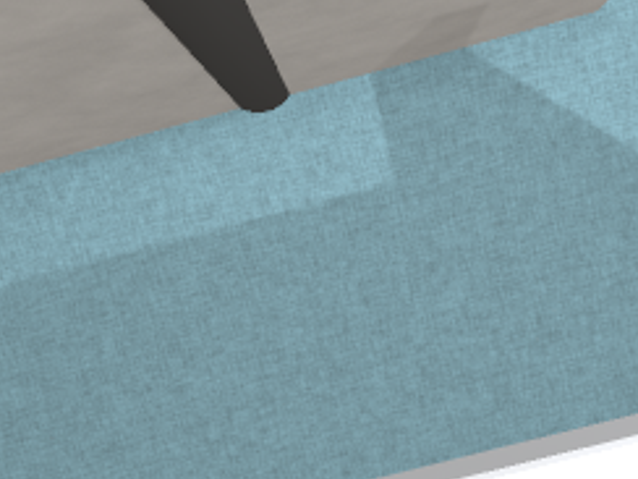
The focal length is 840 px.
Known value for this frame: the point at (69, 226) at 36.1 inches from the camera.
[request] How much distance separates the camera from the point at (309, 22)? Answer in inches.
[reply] 25.4 inches.
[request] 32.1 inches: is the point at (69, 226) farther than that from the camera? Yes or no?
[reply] Yes.
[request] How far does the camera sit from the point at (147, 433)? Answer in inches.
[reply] 36 inches.
